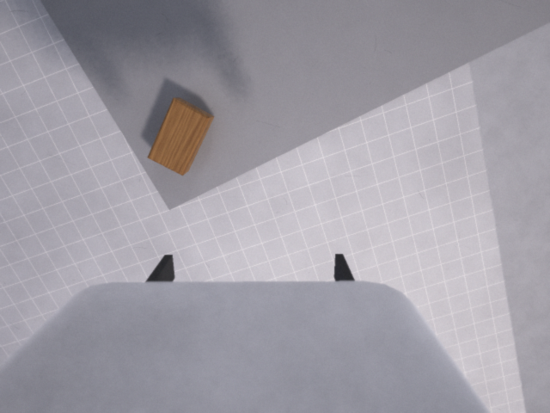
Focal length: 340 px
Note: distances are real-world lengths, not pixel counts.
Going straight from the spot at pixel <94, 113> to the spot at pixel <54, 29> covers 6 cm.
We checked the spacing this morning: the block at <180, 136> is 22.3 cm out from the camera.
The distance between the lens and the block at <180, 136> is 22.3 cm.
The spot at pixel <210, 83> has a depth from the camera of 23.3 cm.
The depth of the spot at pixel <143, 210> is 26 cm.
